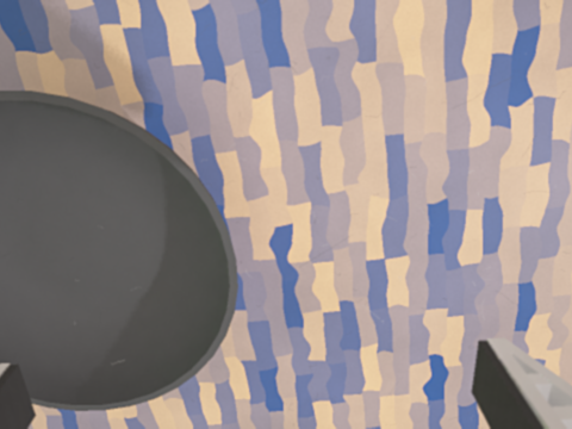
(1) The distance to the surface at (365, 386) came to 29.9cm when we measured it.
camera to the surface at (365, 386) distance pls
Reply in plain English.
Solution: It's 29.9cm.
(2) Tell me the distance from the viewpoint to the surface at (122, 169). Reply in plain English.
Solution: It's 23.5cm away.
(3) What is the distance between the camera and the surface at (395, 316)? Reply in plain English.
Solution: That's 27.7cm.
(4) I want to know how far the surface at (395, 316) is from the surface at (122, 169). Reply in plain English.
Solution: 17.9cm
